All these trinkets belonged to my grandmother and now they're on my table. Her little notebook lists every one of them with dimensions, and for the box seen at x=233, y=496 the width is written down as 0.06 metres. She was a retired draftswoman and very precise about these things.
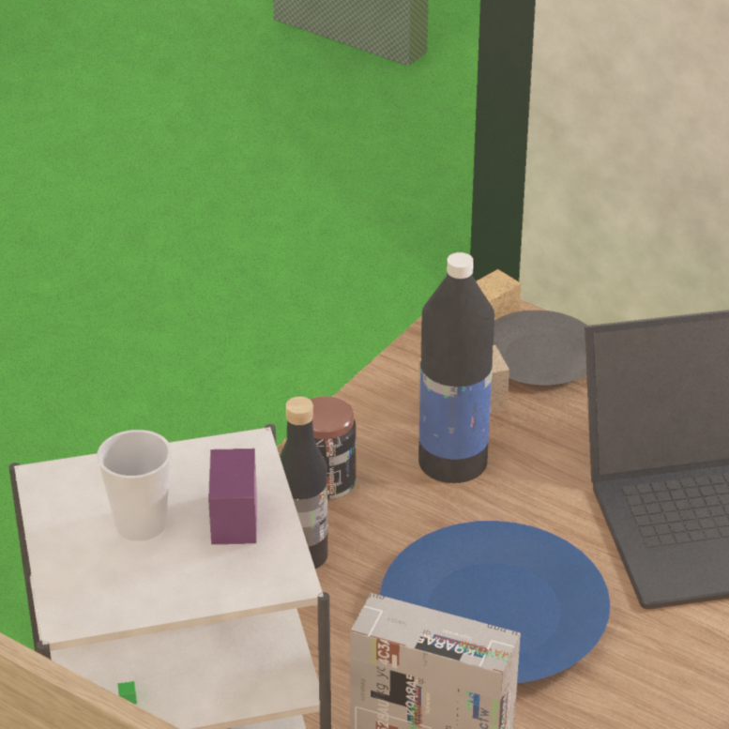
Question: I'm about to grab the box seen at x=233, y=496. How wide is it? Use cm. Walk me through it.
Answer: Real size ~ 6.0 cm (your figure)
There's nothing to calculate: the width is 6.0 cm.
